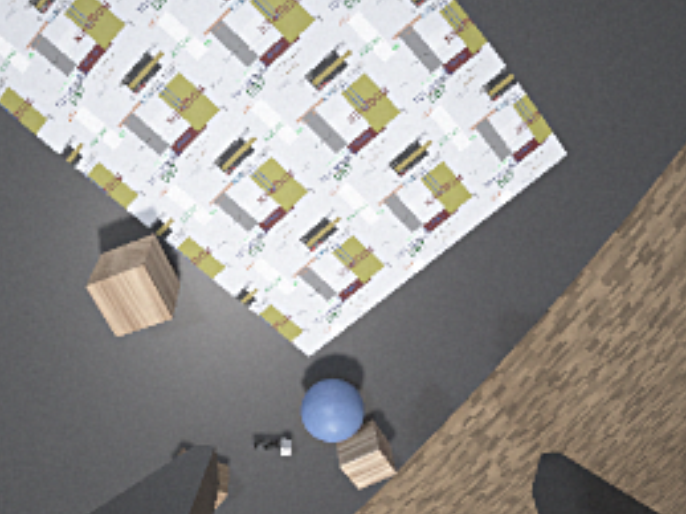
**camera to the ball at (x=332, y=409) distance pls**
37.1 centimeters

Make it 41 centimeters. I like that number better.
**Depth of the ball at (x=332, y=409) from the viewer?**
37.1 centimeters

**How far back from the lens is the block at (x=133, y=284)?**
31.2 centimeters

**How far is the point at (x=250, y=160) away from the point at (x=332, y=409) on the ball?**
16.3 centimeters

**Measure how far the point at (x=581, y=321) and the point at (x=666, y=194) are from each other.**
33.6 centimeters

